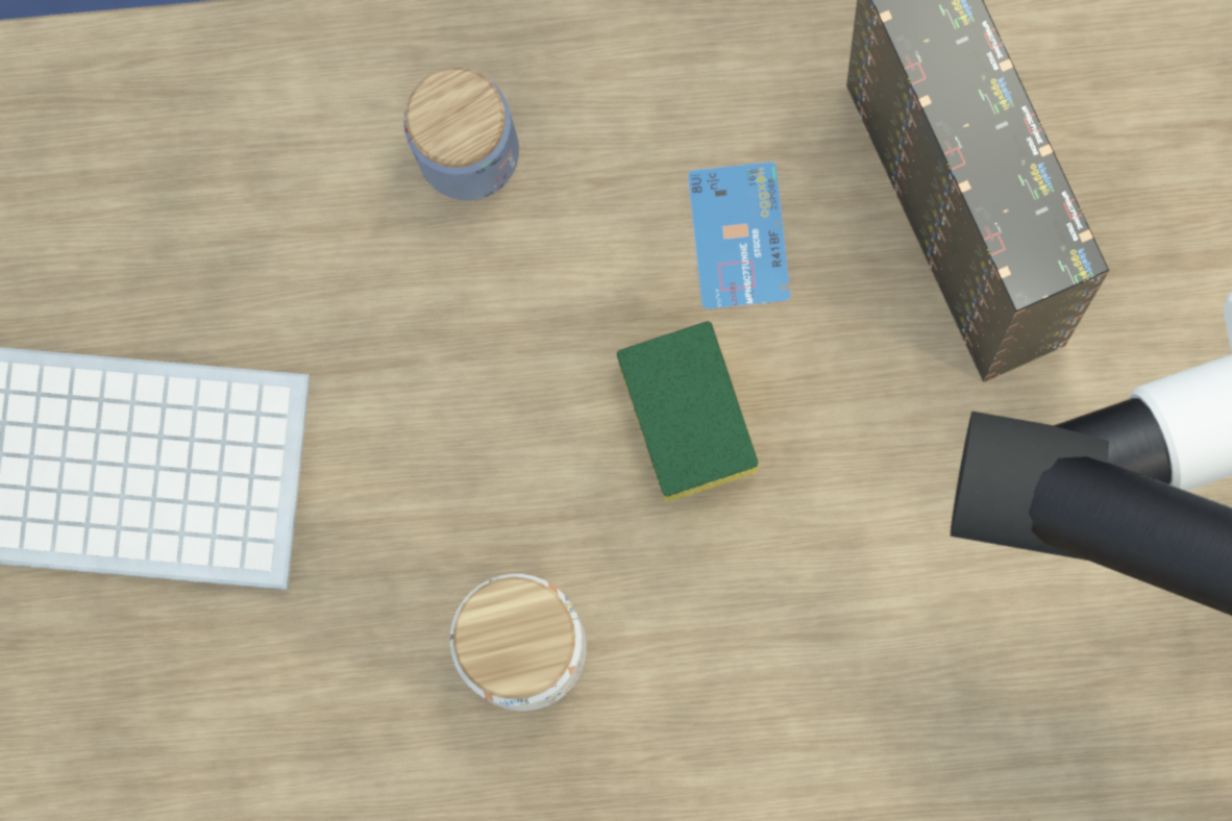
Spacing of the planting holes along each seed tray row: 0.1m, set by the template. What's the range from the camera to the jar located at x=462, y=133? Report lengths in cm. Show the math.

Physical size ≈ 6.1 cm
Endpoints: (414, 155), (508, 112)
Size in the image = sqrt((508 - 414)^2 + (155 - 112)^2) = 103 px
Focal length ≈ 3840 px
Depth = focal length * physical size / size in the image = 3840 * 6.1 / 103 = 227.4 cm
